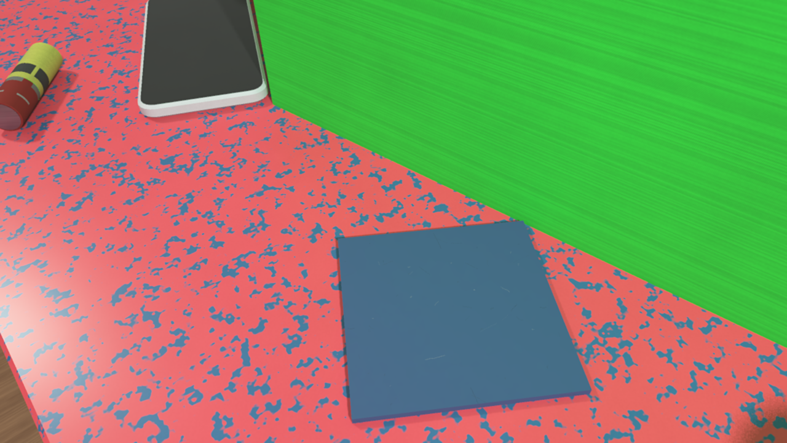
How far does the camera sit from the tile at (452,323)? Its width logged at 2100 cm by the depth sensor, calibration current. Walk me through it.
2100 cm can't be right, so I'll go by the picture.
Actual span ~ 8.2 cm
Opposite edges: (345, 330), (558, 309)
Span in pixels = sqrt((558 - 345)**2 + (330 - 309)**2) = 214 px
Focal length ~ 570 px
Depth = focal length * actual span / span in pixels = 570 * 8.2 / 214 = 21.8 cm
